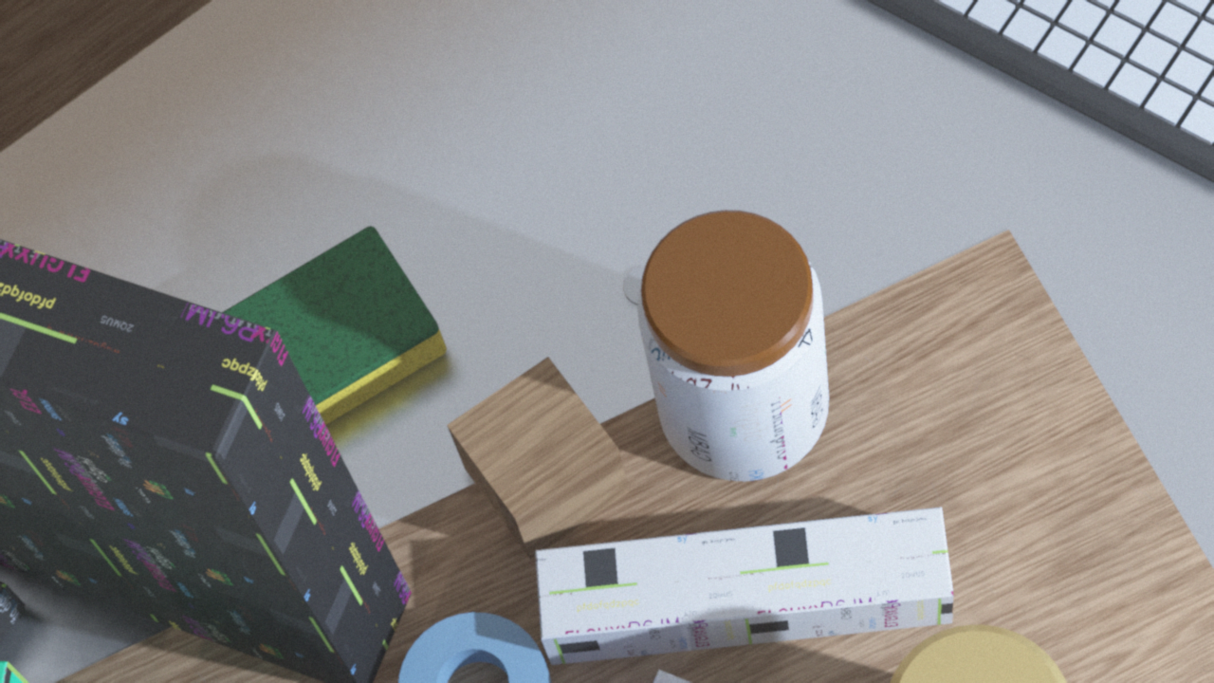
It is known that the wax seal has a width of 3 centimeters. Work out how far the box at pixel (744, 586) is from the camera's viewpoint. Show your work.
True span ≈ 5.2 cm
Opposite edges: (738, 528), (750, 643)
Apparent span = √((750 − 738)² + (643 − 528)²) = 116 px
Focal length ≈ 2800 px
Depth = focal length × true span ÷ apparent span = 2800 × 5.2 ÷ 116 = 125.5 cm
